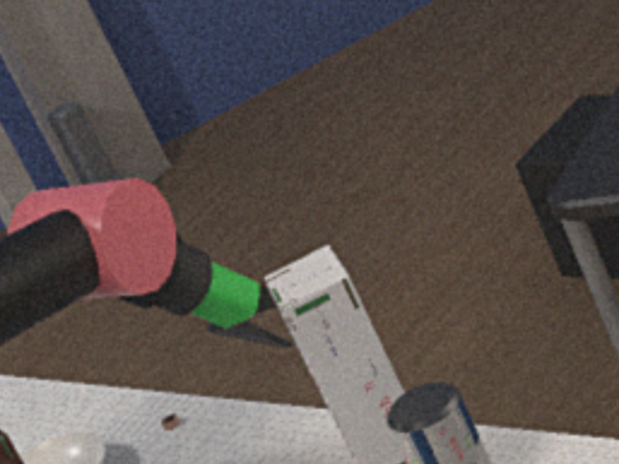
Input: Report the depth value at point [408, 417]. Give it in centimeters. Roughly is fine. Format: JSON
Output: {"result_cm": 191}
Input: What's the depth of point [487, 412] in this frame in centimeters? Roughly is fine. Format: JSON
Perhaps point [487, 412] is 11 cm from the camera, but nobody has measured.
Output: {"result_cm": 342}
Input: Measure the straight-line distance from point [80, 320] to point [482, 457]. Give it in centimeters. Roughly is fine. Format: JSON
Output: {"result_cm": 240}
